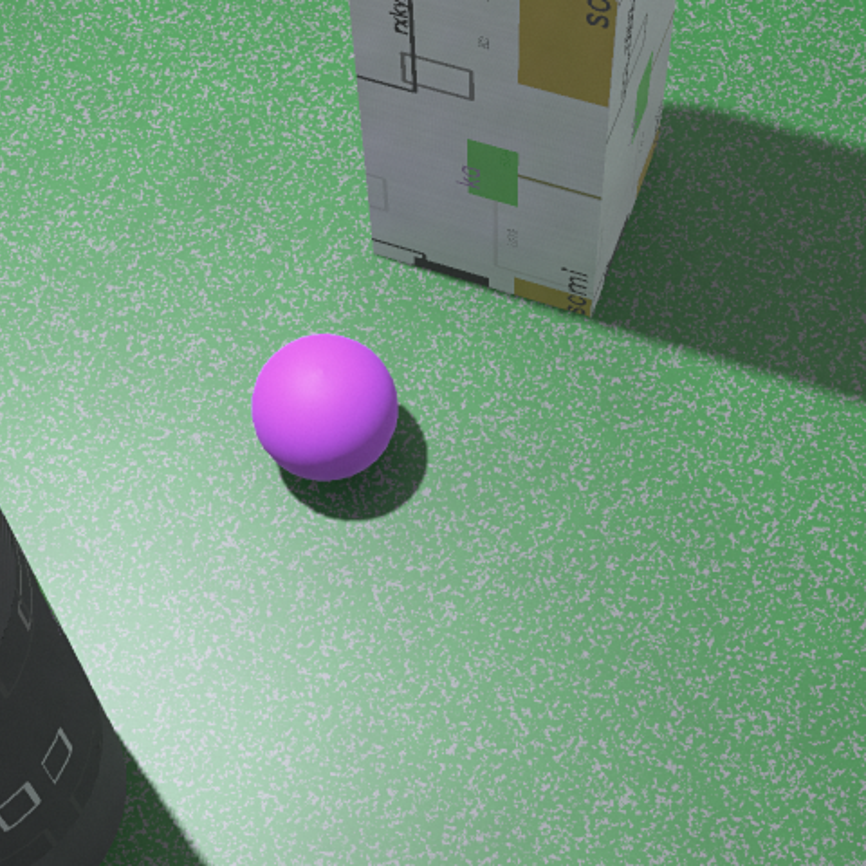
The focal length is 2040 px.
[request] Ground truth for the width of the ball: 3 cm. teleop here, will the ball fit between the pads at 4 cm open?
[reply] yes
